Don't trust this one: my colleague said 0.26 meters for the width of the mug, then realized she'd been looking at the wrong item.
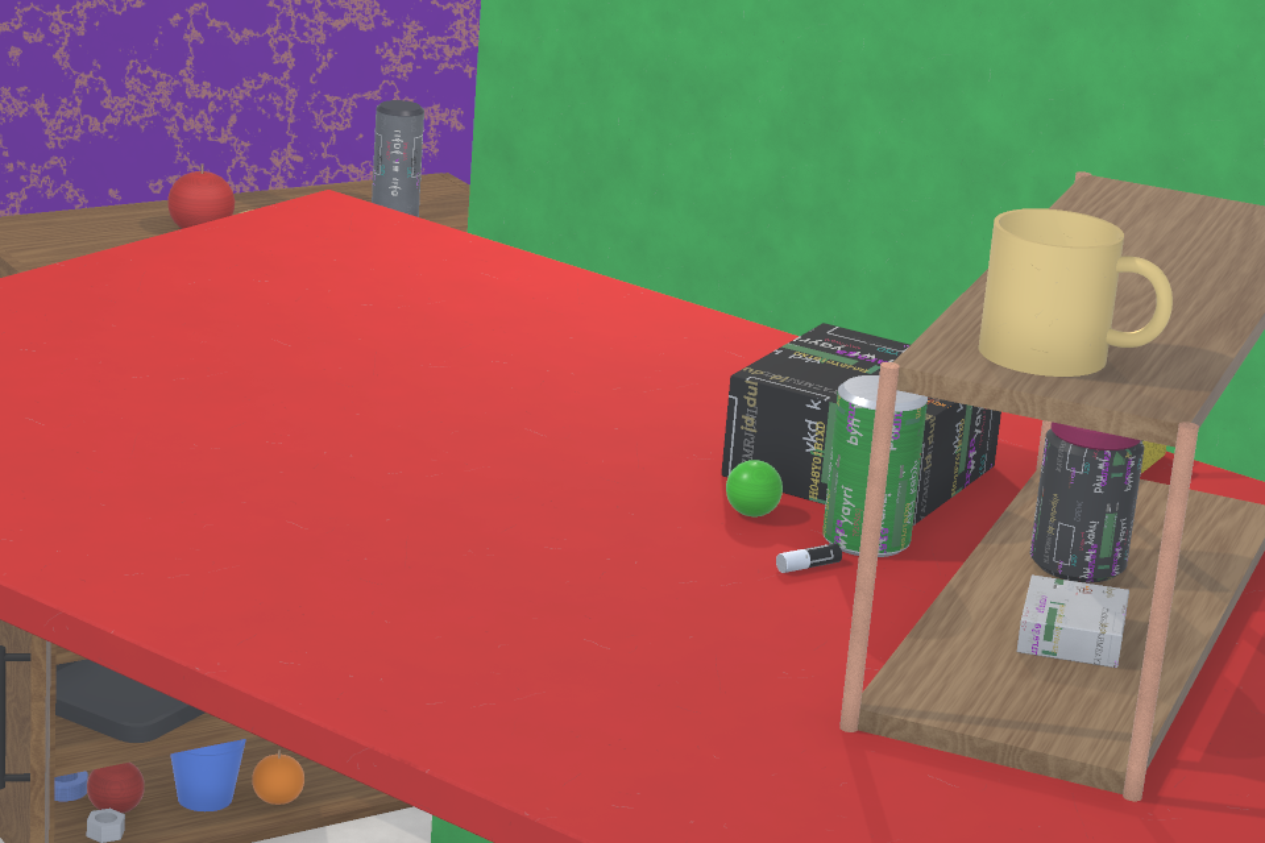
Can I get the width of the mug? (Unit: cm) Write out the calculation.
Depth ≈ 188.8 cm
Opposite edges: (986, 284), (1172, 307)
Apparent size = √((1172 − 986)² + (307 − 284)²) = 187 px
Focal length ≈ 3040 px
Physical size = depth × apparent size ÷ focal length = 188.8 × 187 ÷ 3040 = 11.6 cm
